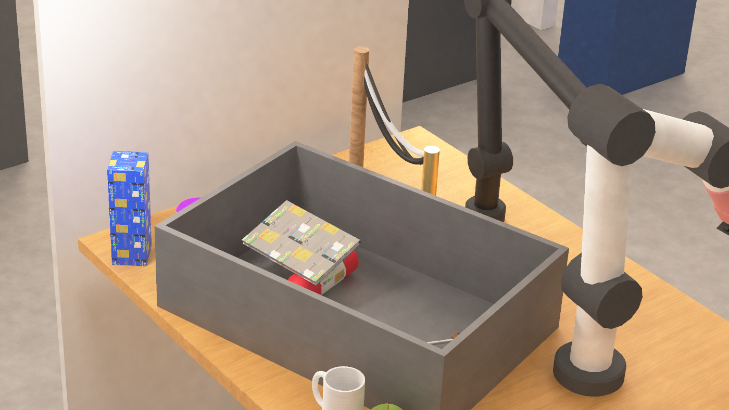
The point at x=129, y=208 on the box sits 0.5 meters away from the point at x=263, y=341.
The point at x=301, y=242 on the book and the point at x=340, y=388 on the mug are 0.5 meters apart.
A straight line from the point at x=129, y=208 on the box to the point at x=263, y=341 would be 0.5 meters long.
